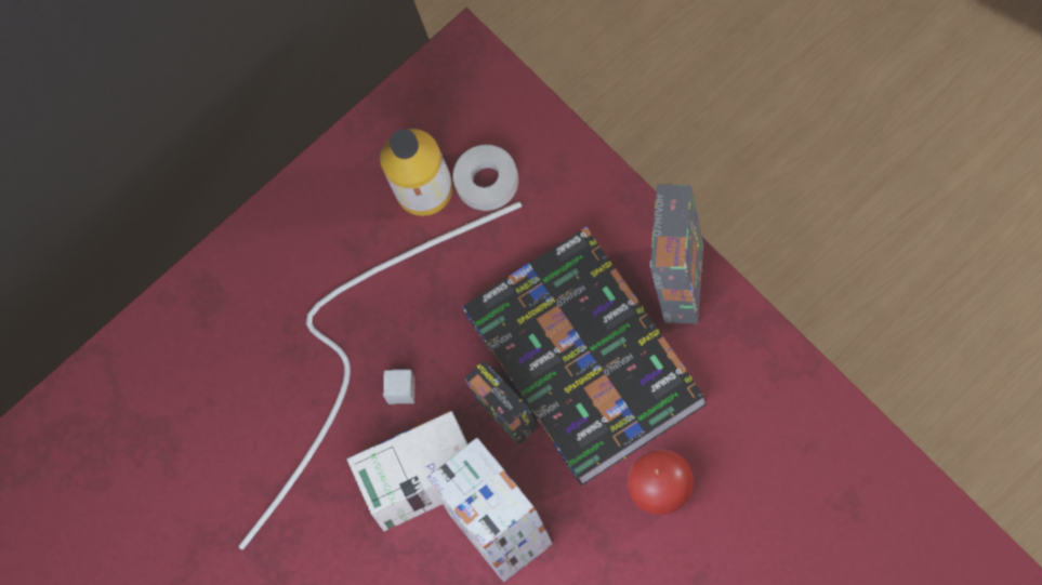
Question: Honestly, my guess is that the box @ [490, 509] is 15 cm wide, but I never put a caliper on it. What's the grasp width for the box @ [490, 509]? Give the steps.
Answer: Distance from the camera ≈ 288.6 cm
Endpoints: (463, 531), (518, 487)
Size in the image = √((518 - 463)² + (531 - 487)²) = 70 px
Focal length ≈ 2820 px
Real size = distance from the camera · size in the image / focal length = 288.6 · 70 / 2820 = 7.2 cm
